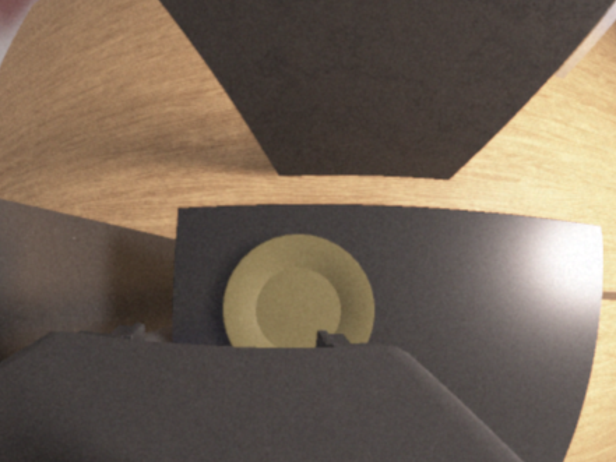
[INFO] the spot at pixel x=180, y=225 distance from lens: 450 millimetres.
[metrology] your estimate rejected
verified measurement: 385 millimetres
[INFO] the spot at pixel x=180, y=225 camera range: 385 millimetres.
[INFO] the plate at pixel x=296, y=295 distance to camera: 352 millimetres.
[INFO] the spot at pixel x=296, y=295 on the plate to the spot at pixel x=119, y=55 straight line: 2043 millimetres.
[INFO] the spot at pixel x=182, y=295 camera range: 369 millimetres.
